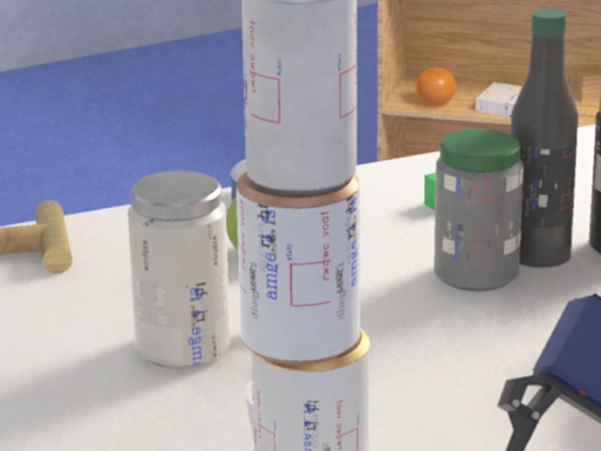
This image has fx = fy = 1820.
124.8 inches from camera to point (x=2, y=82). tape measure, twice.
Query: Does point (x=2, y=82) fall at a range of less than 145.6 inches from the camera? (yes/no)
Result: yes
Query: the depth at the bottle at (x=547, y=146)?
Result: about 47.1 inches
